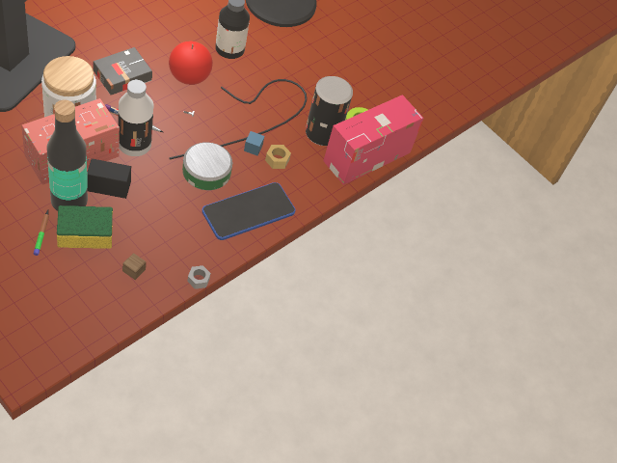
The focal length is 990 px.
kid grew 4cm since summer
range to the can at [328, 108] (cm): 173
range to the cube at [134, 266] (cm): 158
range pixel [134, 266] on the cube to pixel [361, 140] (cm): 44
